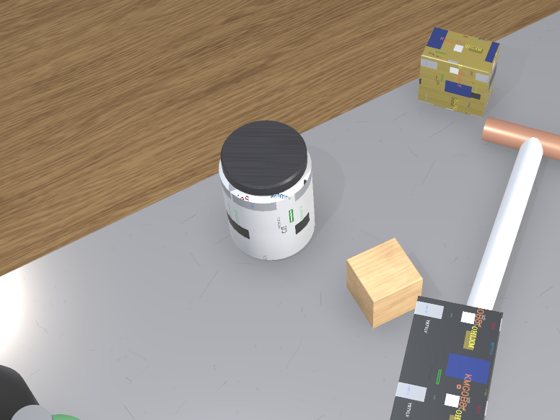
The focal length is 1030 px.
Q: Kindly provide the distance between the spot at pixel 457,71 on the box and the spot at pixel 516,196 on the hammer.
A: Around 151mm
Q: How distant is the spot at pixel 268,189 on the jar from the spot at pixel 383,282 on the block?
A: Around 139mm
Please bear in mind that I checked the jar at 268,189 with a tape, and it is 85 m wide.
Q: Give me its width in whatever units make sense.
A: It looks closer to 85mm, so I'd double-check that 85 m.
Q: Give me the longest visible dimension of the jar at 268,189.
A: Around 143mm
